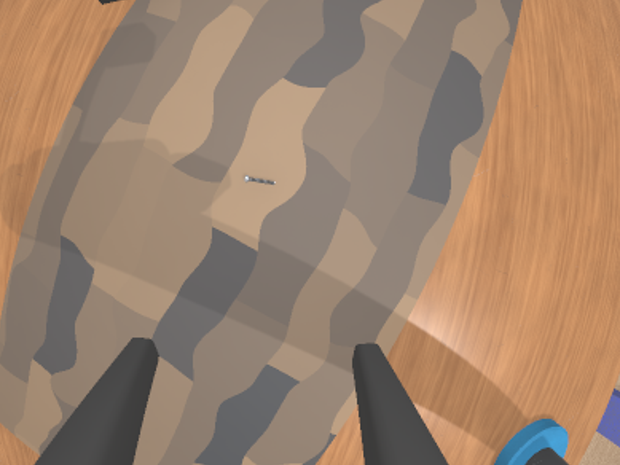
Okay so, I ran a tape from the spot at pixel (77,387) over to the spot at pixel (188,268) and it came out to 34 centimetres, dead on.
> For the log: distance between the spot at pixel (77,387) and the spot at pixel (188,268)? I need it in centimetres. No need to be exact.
It comes to 34 centimetres.
